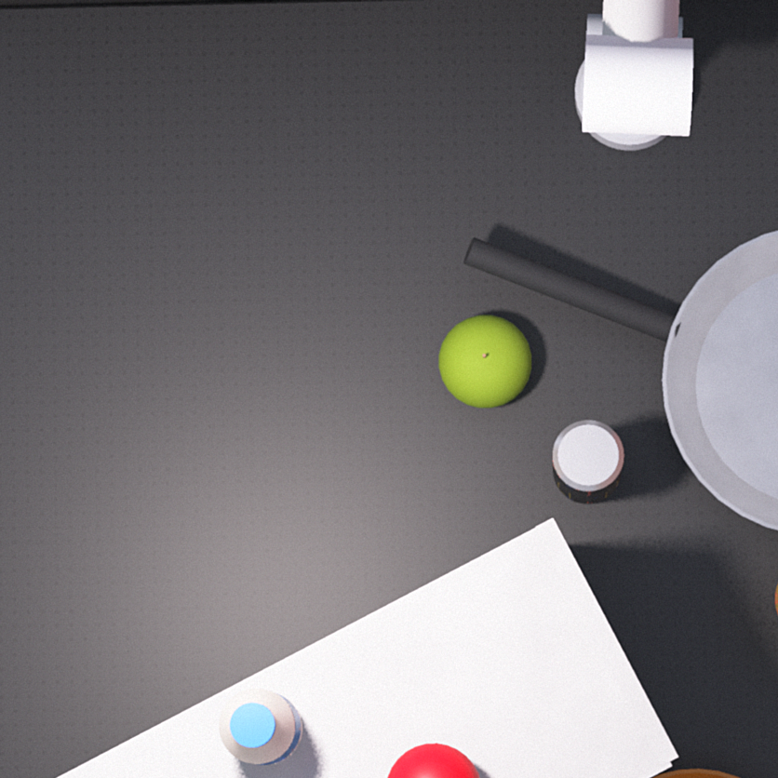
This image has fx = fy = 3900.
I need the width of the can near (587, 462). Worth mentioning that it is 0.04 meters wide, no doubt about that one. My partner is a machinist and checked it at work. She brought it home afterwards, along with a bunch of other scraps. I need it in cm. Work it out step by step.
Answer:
Physical size = 4.0 cm, as given
There's nothing to calculate: the width is 4.0 cm.
